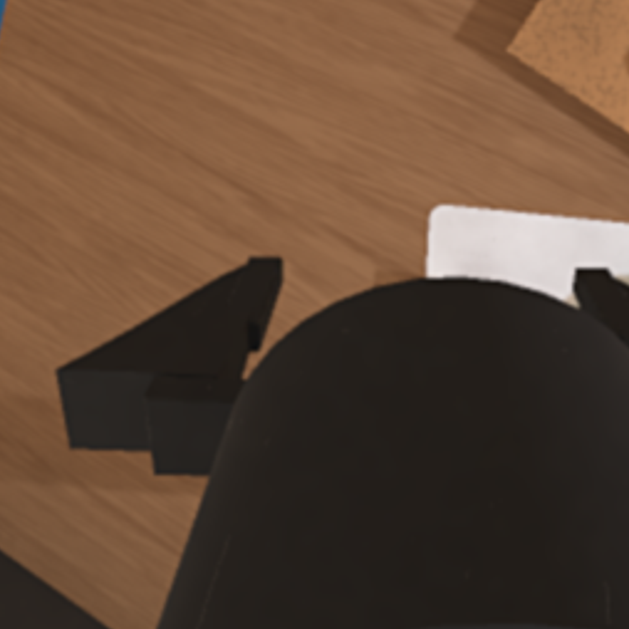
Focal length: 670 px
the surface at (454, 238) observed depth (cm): 47.2
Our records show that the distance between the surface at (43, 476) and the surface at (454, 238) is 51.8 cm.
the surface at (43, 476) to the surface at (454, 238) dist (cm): 51.8
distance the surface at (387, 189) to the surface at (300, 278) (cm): 11
